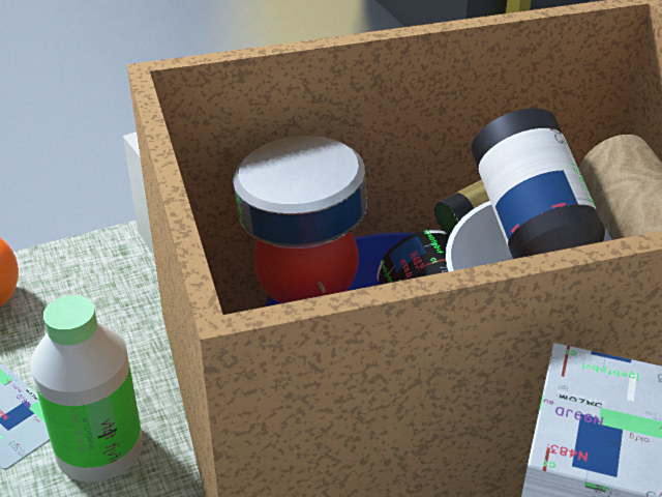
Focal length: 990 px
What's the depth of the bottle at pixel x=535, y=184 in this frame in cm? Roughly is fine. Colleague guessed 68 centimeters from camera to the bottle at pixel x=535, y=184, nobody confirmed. 56 centimeters
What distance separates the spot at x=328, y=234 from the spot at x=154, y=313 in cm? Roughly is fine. 22 centimeters
